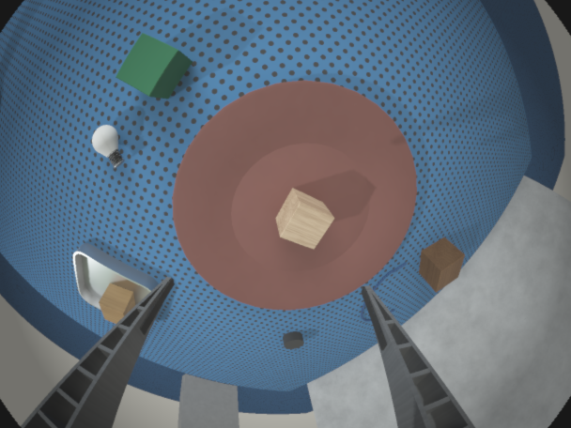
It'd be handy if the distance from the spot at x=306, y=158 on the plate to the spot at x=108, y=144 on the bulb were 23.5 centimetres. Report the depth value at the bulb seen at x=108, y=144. 13.6 centimetres
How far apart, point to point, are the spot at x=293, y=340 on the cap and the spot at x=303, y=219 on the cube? 24.6 centimetres
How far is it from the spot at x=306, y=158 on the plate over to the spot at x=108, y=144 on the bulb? 19 centimetres
